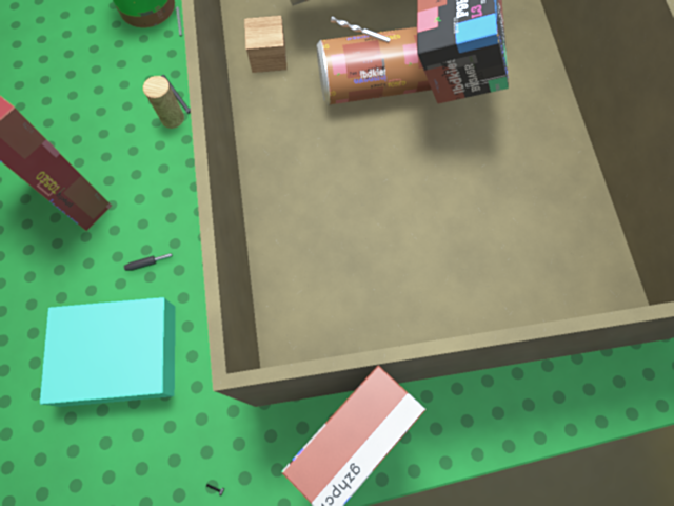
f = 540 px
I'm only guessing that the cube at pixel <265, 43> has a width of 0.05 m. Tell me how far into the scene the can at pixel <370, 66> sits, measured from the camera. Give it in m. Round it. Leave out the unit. 0.55
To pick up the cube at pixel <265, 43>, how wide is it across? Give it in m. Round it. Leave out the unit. 0.04
